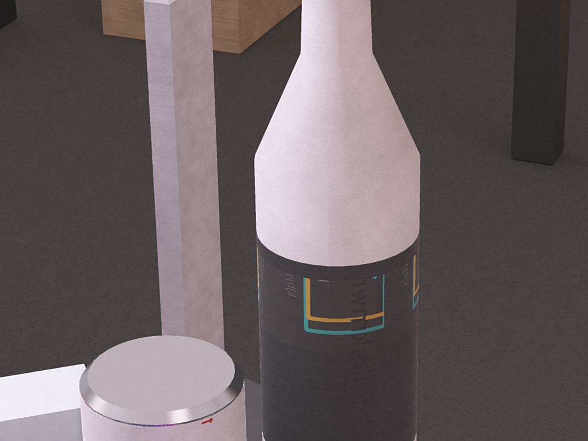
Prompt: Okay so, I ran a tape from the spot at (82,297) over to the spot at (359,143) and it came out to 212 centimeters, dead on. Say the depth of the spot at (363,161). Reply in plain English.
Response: Depth: 83 centimeters.

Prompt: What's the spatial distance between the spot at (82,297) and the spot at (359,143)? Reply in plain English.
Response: It comes to 212 centimeters.

